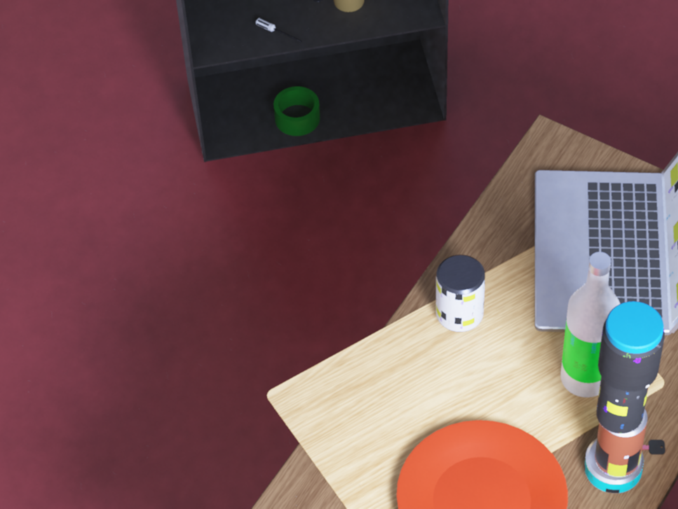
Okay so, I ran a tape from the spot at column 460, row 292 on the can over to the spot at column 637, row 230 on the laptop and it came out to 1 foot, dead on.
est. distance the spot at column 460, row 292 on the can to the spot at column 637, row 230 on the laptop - 1 foot.
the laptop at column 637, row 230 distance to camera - 9 feet.
